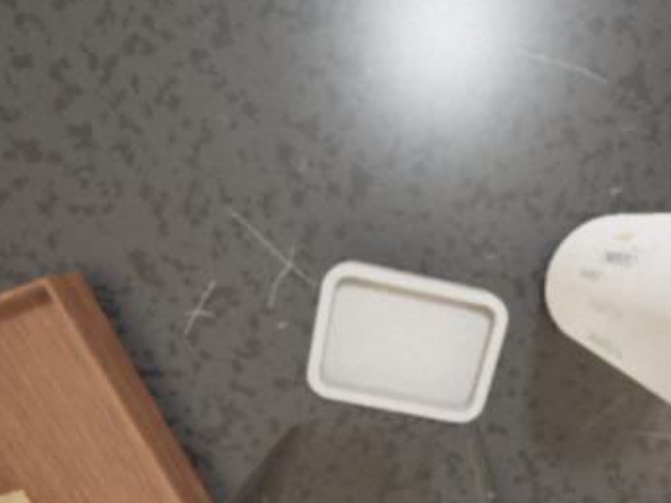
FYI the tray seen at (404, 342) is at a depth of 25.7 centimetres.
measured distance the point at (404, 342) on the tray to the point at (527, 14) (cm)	19.3
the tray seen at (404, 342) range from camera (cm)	25.7
